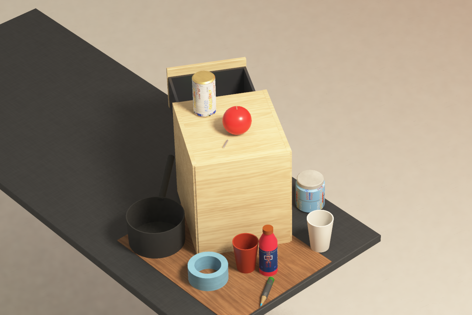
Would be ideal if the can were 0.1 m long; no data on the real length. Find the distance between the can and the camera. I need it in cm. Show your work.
Real size ≈ 13.4 cm
Edges: (203, 70), (204, 116)
Size in the image = sqrt((204 - 203)^2 + (116 - 70)^2) = 46 px
Focal length ≈ 1600 px
Distance from the camera = focal length * real size / size in the image = 1600 * 13.4 / 46 = 466.1 cm
